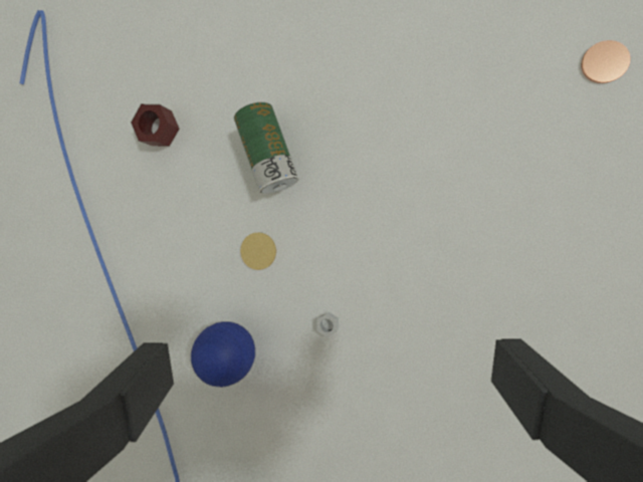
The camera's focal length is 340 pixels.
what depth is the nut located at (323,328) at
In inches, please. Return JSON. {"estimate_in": 8.6}
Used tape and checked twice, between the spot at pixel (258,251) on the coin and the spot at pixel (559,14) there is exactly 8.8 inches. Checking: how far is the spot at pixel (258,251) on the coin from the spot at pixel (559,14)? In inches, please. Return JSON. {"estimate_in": 8.8}
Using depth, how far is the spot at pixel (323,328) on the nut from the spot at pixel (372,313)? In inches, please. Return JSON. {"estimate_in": 1.3}
